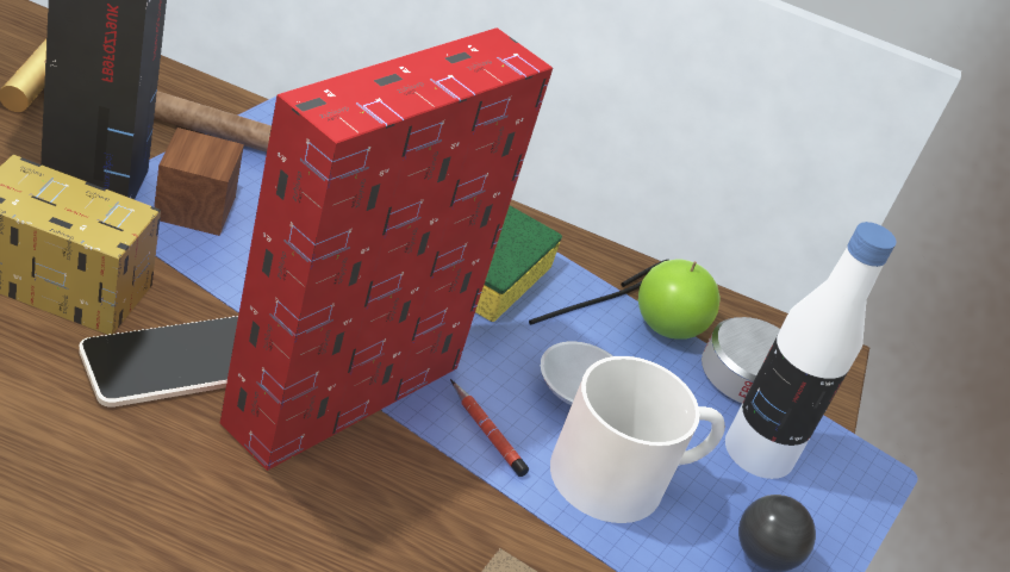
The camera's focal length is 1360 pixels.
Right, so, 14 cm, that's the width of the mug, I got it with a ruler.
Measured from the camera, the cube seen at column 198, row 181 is 128 cm away.
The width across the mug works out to 14 cm.
